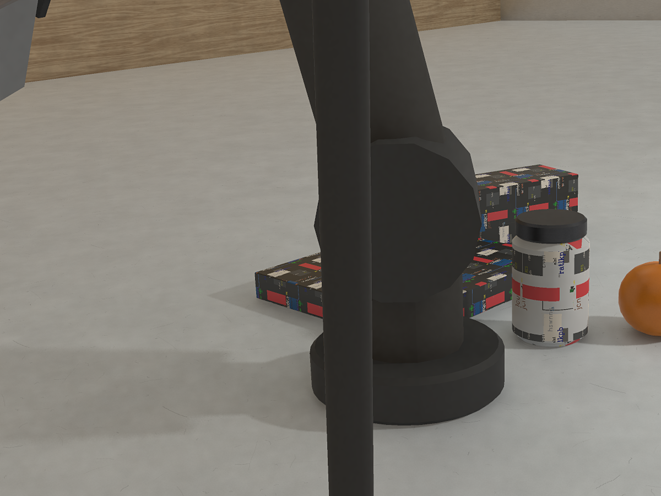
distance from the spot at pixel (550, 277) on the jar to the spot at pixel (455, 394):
0.156m
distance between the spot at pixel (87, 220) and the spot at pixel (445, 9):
3.6m
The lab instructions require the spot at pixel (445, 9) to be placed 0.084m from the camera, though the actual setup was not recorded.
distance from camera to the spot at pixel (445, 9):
4.621m
